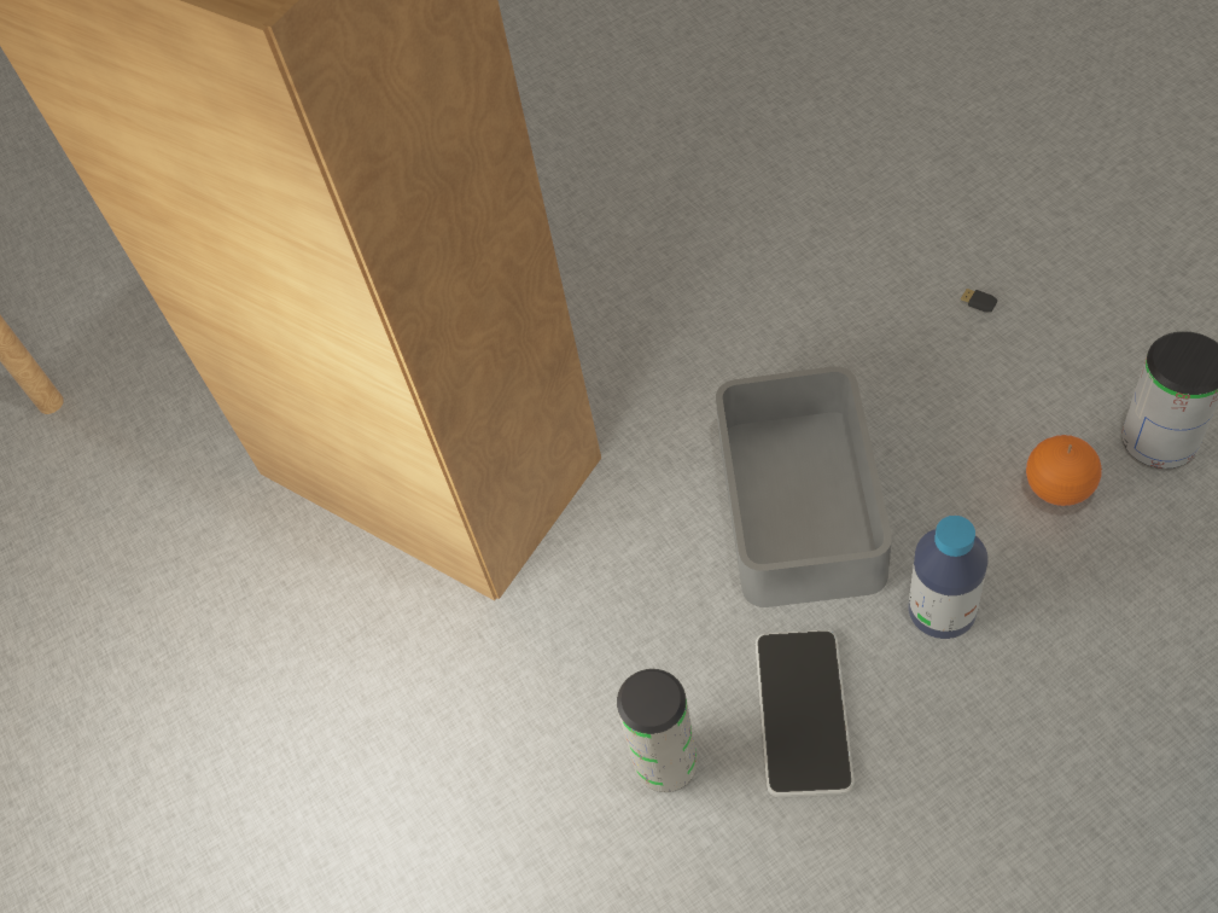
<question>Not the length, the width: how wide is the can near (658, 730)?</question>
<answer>Just about 0.049 meters.</answer>
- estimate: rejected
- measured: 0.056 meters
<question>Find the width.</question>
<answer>No need to estimate: it's 0.056 meters.</answer>
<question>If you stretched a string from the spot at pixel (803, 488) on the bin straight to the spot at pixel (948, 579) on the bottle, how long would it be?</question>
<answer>Straight line: 0.235 meters.</answer>
